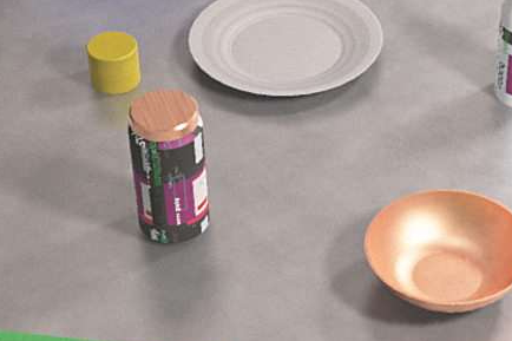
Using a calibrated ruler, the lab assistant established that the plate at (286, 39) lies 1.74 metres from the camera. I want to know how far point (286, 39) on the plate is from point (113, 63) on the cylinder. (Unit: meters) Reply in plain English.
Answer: Straight-line distance, point (286, 39) on the plate to point (113, 63) on the cylinder: 0.21 m.
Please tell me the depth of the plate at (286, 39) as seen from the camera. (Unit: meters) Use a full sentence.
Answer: Seen from the camera, the plate at (286, 39) lies at a depth of 1.74 m.
